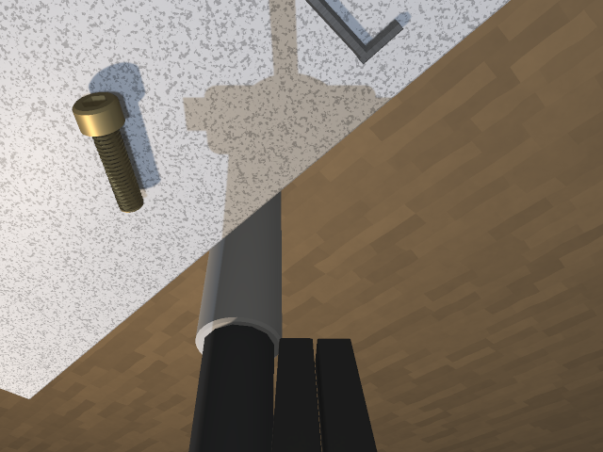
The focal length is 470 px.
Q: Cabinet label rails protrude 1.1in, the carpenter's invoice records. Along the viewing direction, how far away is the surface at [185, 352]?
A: about 72.2in
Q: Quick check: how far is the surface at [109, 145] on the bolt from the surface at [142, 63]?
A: about 2.4in
